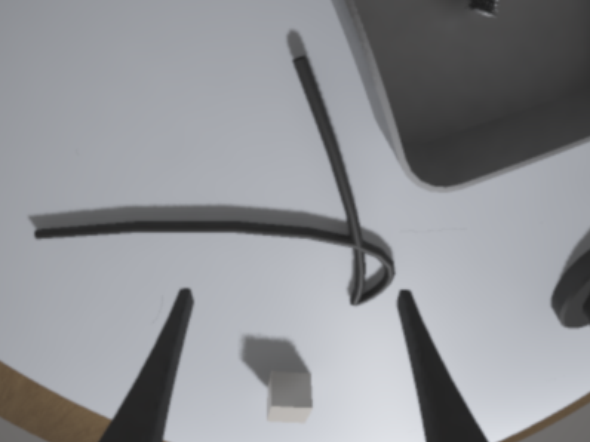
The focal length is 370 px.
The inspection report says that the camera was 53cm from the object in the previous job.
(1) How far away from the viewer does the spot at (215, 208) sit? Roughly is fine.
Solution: 19cm
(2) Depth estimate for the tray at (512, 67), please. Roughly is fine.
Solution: 14cm
